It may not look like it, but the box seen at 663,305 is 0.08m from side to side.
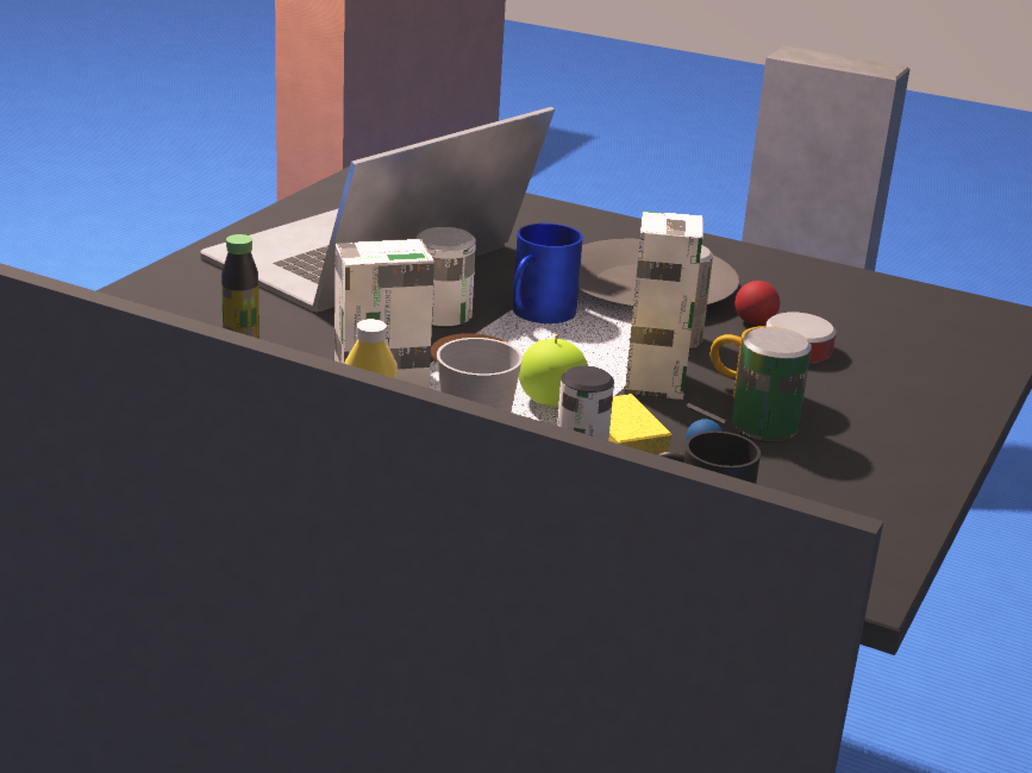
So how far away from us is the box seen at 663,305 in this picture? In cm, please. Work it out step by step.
Actual size: about 8.0 cm (your figure)
Endpoints: (633, 301), (692, 307)
Size in pixels = sqrt((692 - 633)^2 + (307 - 301)^2) = 59 px
Focal length: about 1570 px
Depth = focal length * actual size / size in pixels = 1570 * 8.0 / 59 = 212.9 cm
